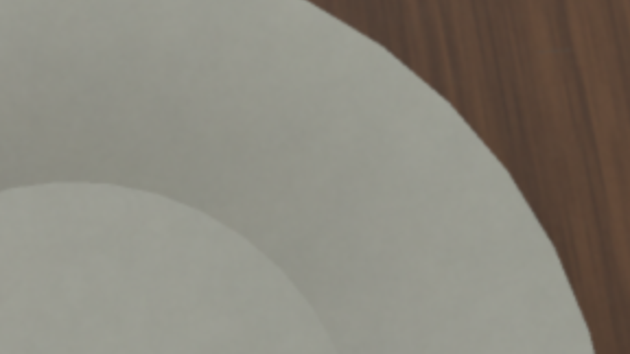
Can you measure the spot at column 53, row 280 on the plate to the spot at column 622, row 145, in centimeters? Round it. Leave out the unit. 9
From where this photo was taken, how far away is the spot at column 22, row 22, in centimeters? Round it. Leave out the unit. 18
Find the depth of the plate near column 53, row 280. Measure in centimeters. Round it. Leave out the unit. 18
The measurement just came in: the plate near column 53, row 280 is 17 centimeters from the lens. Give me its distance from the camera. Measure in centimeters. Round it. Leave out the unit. 17
